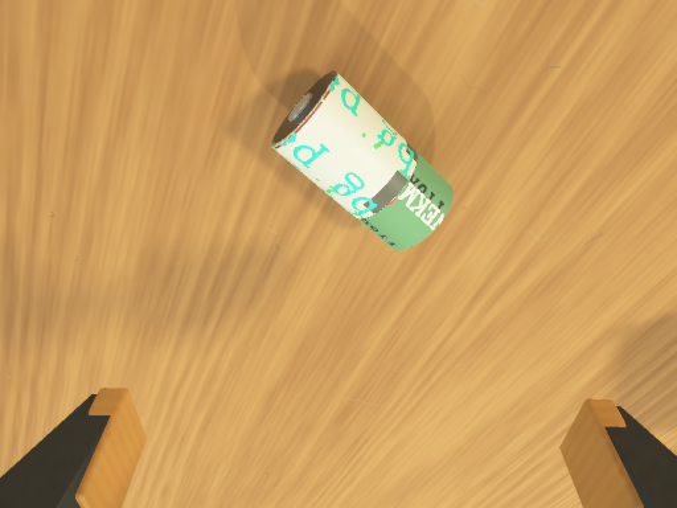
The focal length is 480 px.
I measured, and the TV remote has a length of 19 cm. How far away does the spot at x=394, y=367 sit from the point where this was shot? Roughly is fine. 26 cm
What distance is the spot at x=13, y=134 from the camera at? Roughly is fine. 19 cm
